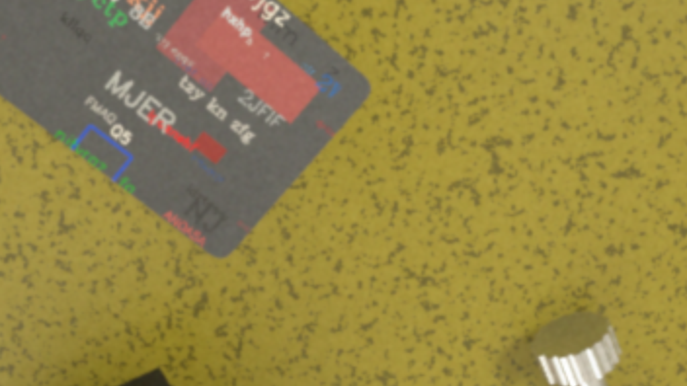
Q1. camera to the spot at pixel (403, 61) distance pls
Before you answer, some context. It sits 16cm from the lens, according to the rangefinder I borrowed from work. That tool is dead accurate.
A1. 16cm.

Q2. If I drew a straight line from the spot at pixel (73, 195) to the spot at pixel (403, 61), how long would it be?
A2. 6.6cm.

